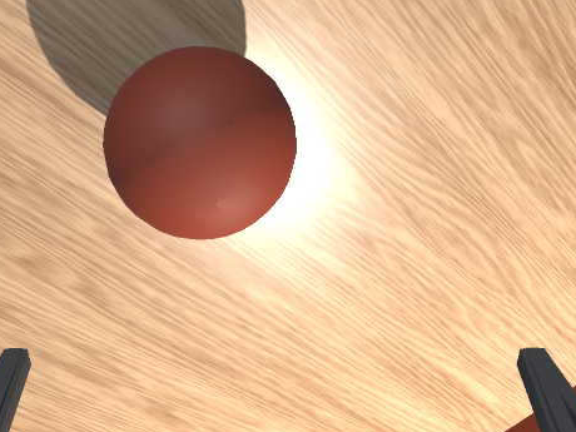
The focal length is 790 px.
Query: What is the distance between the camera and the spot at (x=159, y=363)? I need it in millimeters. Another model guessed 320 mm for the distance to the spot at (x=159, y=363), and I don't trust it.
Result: About 393 mm.
